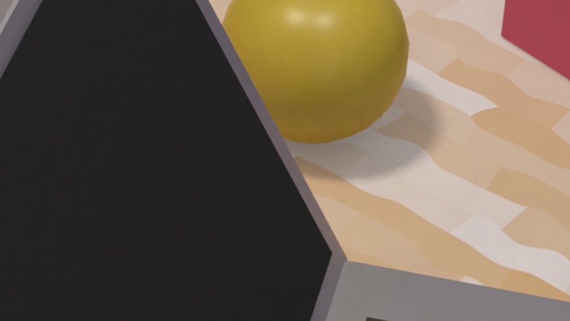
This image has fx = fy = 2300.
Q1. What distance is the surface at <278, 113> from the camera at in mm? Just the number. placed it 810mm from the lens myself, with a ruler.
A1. 810

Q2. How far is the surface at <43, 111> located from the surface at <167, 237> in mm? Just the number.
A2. 68

